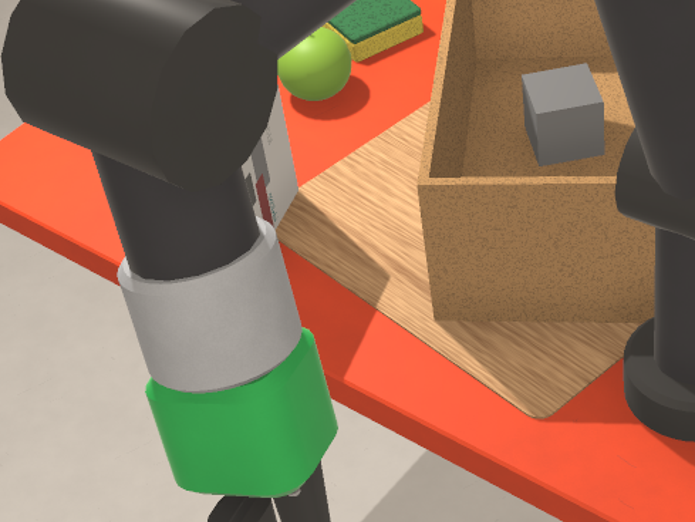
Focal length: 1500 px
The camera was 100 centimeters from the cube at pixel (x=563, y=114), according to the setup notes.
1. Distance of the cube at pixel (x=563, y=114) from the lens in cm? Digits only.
100
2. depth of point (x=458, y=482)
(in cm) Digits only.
169.3
